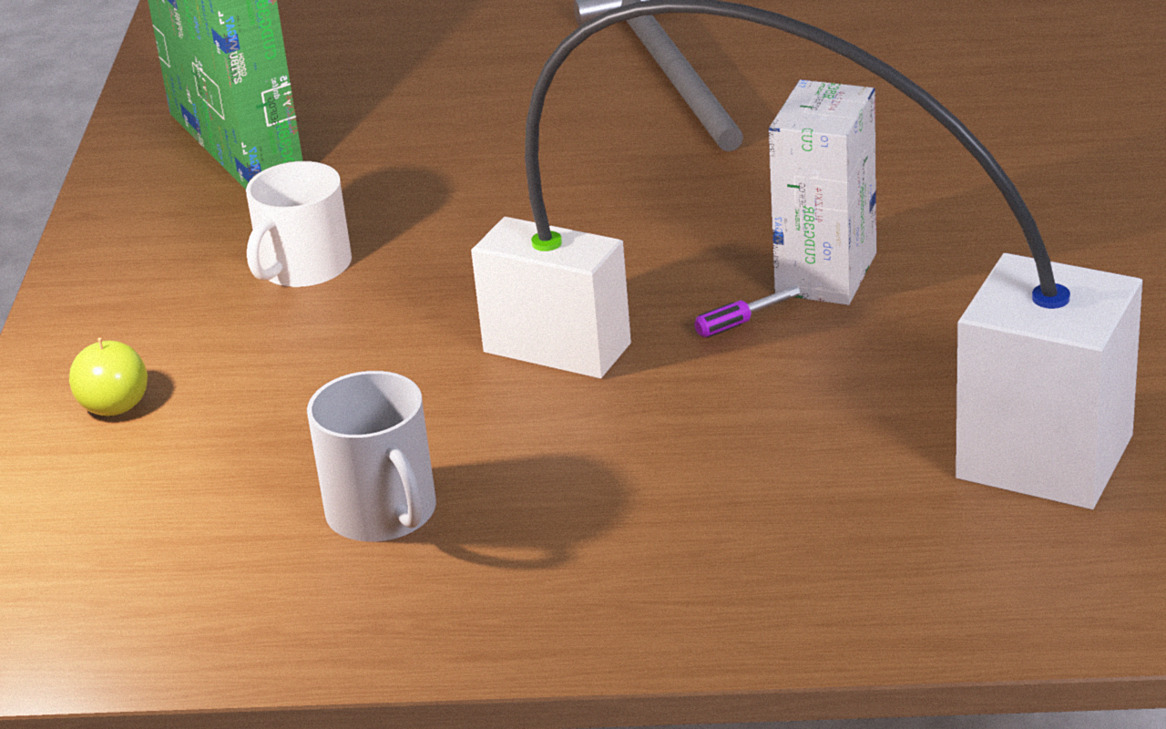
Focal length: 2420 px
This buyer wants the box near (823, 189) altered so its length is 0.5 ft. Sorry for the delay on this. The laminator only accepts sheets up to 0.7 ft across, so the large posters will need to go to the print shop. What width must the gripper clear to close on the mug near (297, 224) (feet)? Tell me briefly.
For the mug near (297, 224), the width is 0.3 ft.
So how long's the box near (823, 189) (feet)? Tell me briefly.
Along its longest axis, the box near (823, 189) measures 0.6 ft.
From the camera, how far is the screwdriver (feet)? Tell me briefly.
The camera is separated from the screwdriver by 6.6 ft.
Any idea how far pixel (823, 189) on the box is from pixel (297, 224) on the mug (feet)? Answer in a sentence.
A straight line from pixel (823, 189) on the box to pixel (297, 224) on the mug would be 1.5 ft long.
